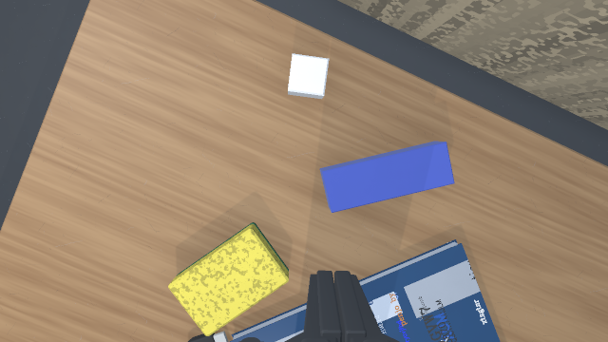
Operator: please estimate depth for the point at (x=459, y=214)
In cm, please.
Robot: Close to 36.6 centimeters.
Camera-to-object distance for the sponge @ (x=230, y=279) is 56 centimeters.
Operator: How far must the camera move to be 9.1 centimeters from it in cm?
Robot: It works out to 46.9 centimeters.
